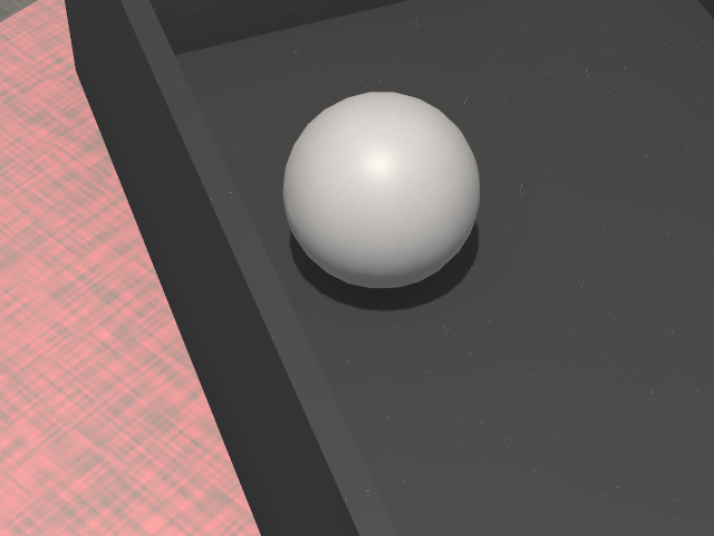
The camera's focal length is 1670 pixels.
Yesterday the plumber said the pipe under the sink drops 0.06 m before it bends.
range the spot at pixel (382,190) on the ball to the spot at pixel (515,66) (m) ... 0.151
